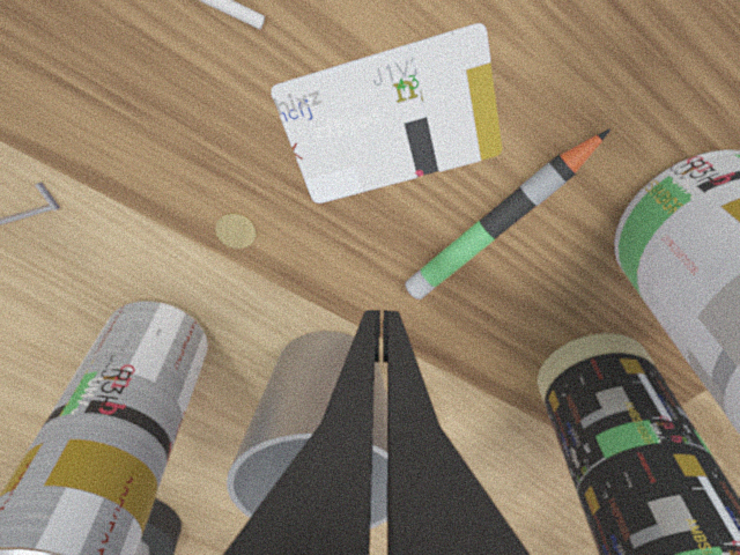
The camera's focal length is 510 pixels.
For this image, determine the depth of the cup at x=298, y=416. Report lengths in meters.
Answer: Estimated at 0.219 meters.
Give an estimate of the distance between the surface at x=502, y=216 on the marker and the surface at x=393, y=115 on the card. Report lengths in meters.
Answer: Around 0.066 meters, point to point.
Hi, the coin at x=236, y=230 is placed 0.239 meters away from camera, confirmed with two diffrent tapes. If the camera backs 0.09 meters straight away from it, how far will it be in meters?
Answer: That would be 0.329 meters.
